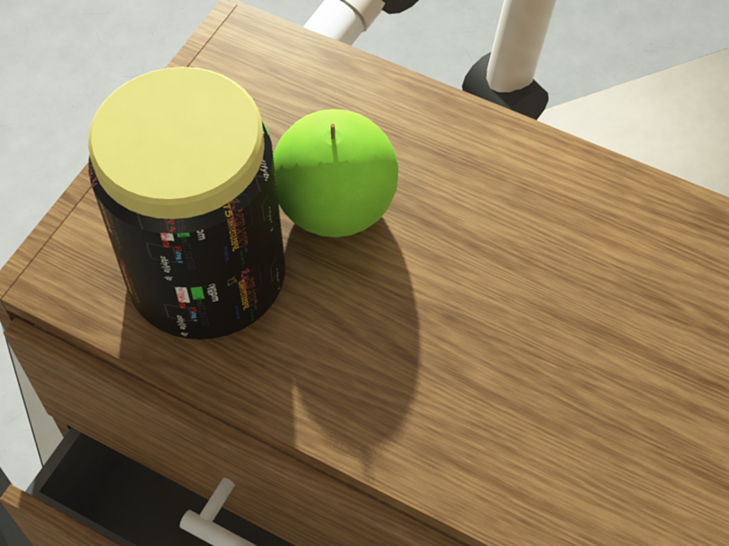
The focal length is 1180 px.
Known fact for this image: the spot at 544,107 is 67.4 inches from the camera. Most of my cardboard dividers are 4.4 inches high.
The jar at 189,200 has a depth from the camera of 25.7 inches.
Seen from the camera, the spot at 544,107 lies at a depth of 67.4 inches.
